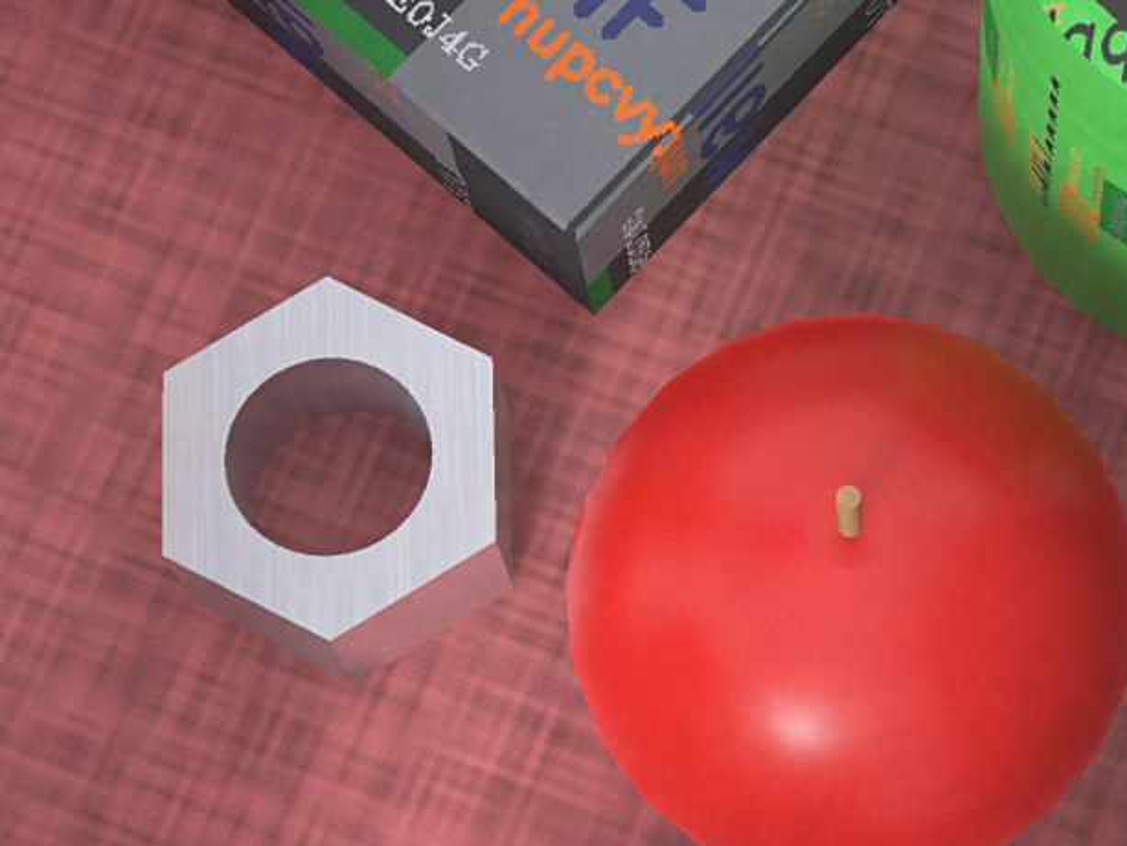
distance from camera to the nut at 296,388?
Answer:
~45.4 centimeters
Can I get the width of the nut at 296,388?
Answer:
~4.3 centimeters
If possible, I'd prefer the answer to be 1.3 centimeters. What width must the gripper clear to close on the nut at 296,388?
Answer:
~4.3 centimeters
